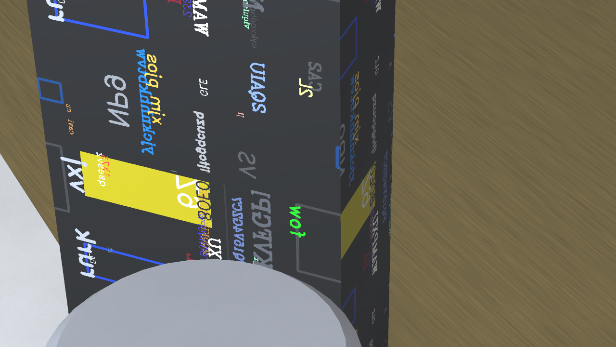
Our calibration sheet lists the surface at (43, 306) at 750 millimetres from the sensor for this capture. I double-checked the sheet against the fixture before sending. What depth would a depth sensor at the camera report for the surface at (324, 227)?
Approximately 616 millimetres
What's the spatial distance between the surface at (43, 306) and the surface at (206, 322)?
Approximately 254 millimetres
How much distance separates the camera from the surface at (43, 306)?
750 millimetres
